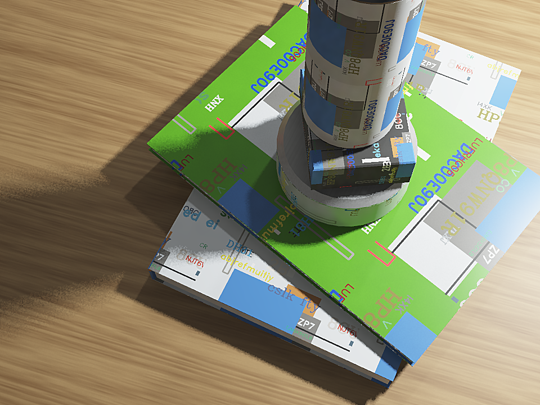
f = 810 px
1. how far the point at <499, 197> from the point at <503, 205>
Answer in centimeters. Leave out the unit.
0.6
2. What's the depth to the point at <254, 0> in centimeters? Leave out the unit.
60.8
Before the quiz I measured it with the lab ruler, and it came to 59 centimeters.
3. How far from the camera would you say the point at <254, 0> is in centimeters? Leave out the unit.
59
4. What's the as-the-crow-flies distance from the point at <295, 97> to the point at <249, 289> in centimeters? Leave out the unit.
13.1
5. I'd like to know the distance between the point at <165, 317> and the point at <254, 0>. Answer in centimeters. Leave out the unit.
24.4
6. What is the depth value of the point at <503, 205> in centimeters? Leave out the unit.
48.9
